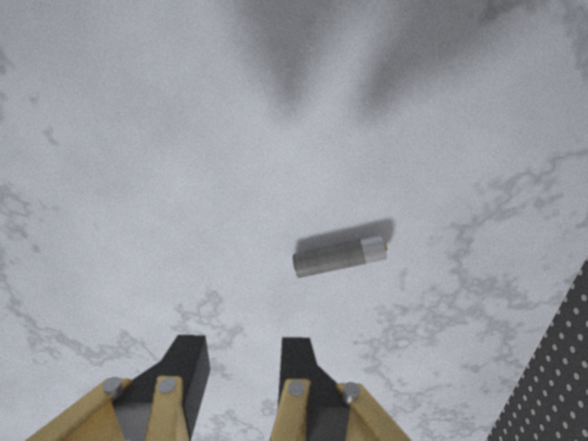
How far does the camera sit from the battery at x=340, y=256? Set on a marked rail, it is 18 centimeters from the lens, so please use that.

18 centimeters

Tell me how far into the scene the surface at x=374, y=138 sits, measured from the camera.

roughly 16.2 centimeters

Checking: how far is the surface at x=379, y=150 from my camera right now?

roughly 16.5 centimeters

